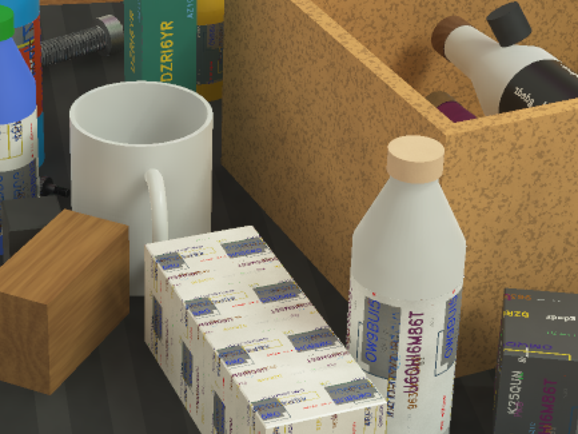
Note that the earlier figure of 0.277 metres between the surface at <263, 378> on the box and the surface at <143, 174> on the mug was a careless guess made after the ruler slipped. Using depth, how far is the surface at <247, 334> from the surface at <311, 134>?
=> 0.207 metres.
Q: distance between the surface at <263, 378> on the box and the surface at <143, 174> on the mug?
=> 0.206 metres.
